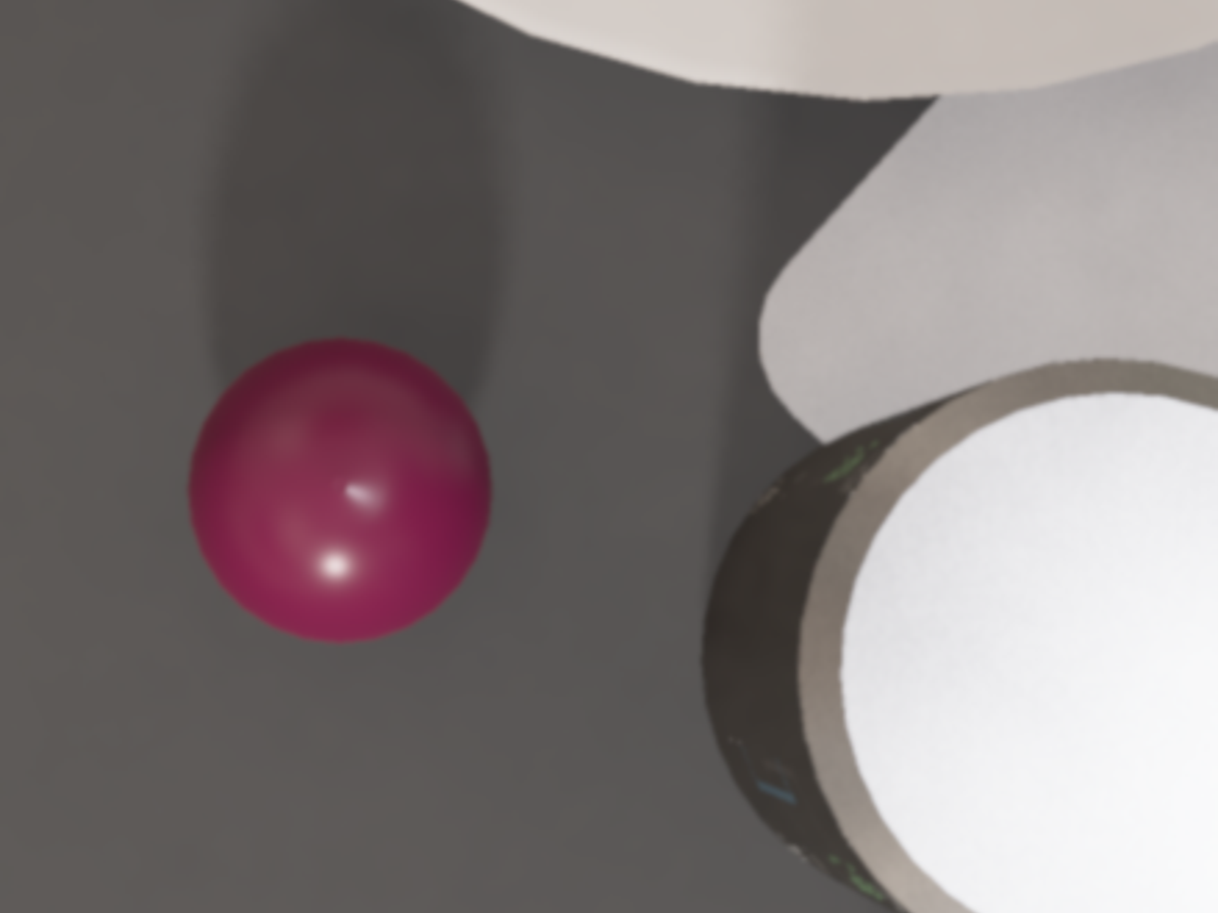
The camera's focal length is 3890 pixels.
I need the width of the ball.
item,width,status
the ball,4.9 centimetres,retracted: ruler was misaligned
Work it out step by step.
Distance: about 49.9 cm
Edge pixels: (233, 596), (444, 384)
Apparent size = sqrt((444 - 233)^2 + (596 - 384)^2) = 299 px
Actual size = distance * apparent size / focal length = 49.9 * 299 / 3890 = 3.8 cm
